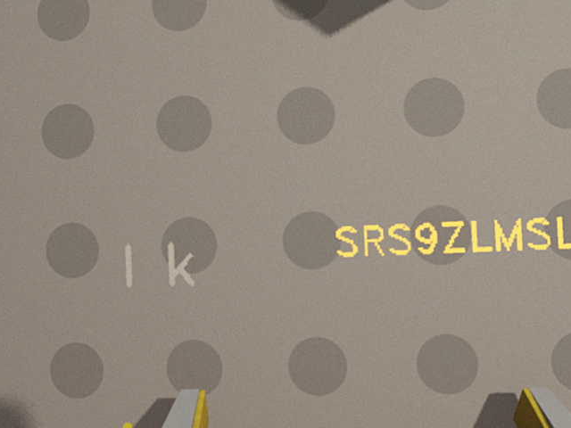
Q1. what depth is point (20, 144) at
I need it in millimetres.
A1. The depth is 125 mm.

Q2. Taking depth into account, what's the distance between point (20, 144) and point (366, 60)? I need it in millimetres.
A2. 91 mm

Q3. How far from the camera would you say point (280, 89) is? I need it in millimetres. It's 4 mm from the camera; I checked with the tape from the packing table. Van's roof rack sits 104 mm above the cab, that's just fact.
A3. 4 mm can't be right. It looks like about 120 mm.

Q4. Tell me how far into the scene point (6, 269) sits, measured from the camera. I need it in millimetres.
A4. I'd estimate 125 mm.

